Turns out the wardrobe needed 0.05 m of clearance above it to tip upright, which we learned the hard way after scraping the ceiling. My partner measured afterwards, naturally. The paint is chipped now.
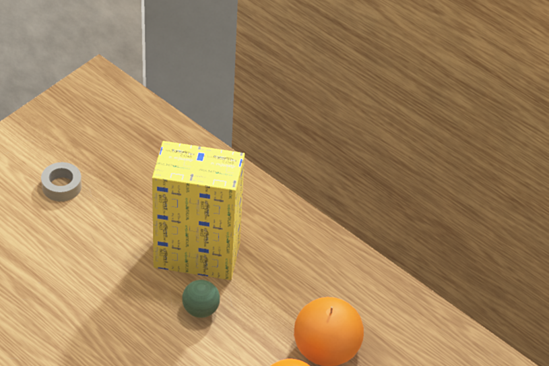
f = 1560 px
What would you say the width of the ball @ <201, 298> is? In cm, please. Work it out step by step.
Distance ≈ 188.6 cm
Opposite edges: (187, 285), (213, 311)
Span in the image = sqrt((213 - 187)^2 + (311 - 285)^2) = 37 px
True span = distance * span in the image / focal length = 188.6 * 37 / 1560 = 4.5 cm
